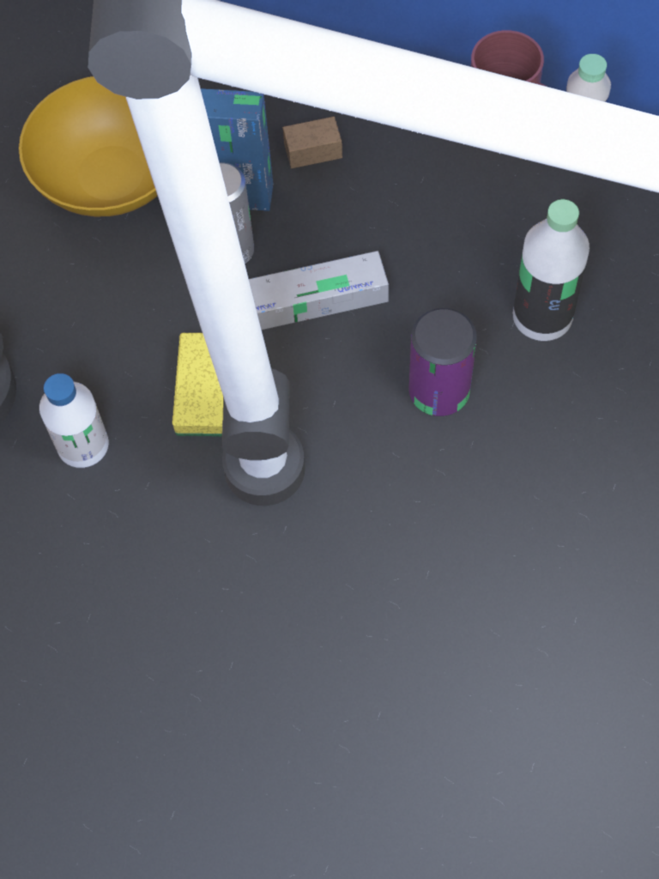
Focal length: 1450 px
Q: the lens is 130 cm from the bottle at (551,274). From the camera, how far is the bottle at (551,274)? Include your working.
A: Distance from the camera = 130.0 cm (from the question)
No estimate is needed, so the answer is 130.0 cm.
